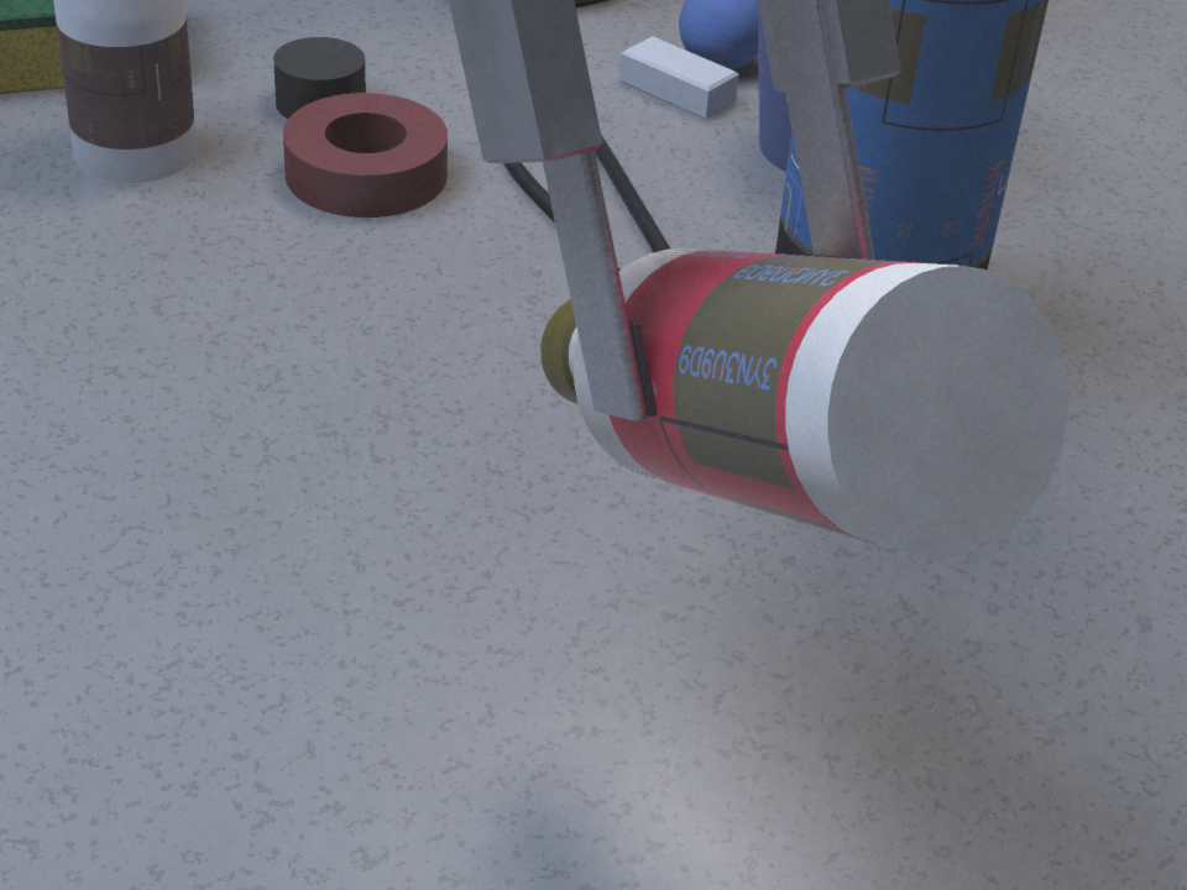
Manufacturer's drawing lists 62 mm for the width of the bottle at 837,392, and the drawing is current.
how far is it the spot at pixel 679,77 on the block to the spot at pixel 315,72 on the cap roughly 174 mm
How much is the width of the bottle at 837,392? 62 mm
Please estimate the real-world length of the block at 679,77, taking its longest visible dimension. roughly 60 mm
